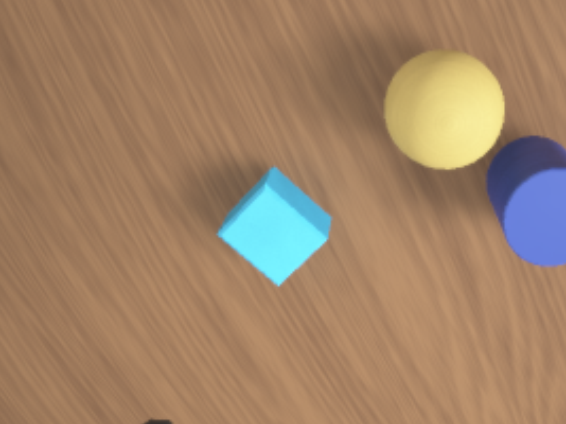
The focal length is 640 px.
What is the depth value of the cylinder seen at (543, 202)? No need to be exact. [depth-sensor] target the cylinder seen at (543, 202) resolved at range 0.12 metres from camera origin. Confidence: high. 0.12 metres
